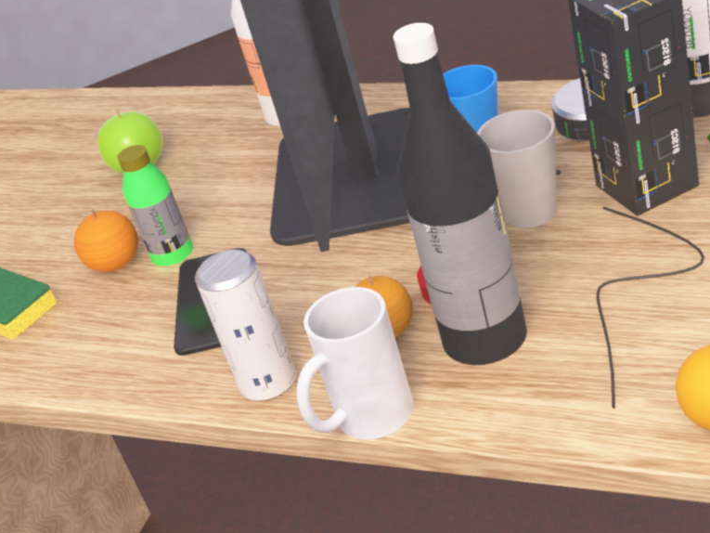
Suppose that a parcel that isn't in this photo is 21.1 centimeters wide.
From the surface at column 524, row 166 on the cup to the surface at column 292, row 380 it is 29.2 centimeters.
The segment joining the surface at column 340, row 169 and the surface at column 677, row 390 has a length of 53.4 centimeters.
